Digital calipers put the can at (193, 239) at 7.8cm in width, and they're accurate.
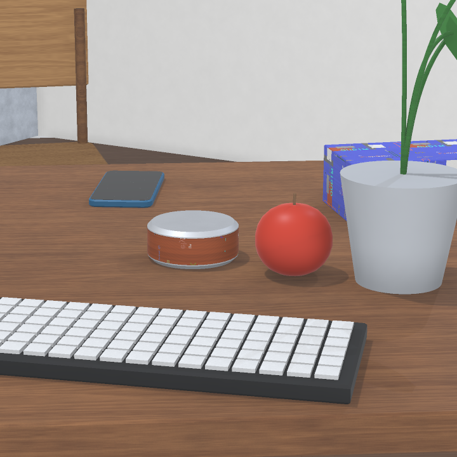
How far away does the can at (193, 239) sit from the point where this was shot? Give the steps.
Actual span = 7.8 cm (from the question)
Opposite edges: (147, 239), (238, 239)
Span in the image = 238 − 147 = 91 px
Focal length ≈ 1280 px
Distance = focal length × actual span / span in the image = 1280 × 7.8 / 91 = 109.7 cm
